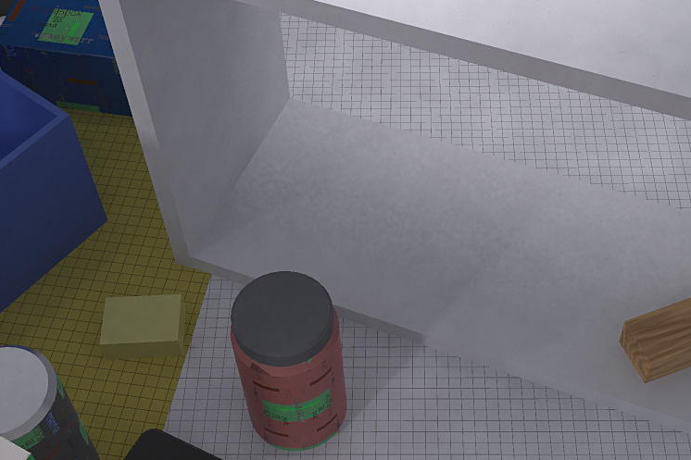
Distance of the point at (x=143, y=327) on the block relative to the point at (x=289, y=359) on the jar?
about 17.5 cm
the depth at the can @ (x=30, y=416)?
about 62.6 cm
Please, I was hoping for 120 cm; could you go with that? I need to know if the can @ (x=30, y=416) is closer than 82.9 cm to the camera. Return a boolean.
true
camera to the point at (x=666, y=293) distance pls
about 78.2 cm
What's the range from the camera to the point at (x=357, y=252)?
about 81.8 cm
